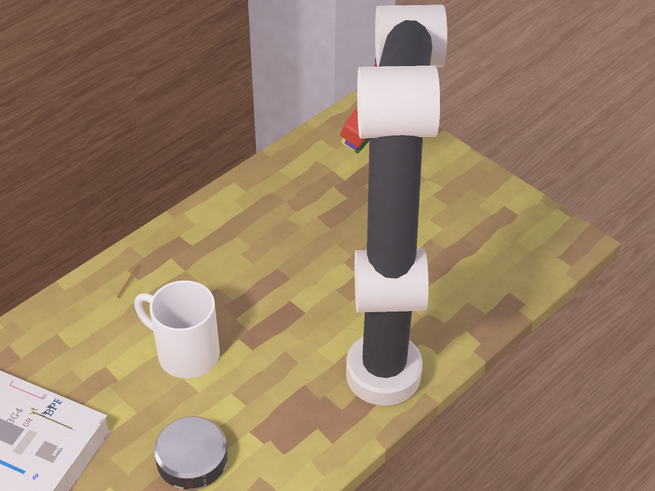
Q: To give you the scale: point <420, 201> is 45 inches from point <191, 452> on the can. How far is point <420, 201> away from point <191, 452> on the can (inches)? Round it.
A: 45 inches
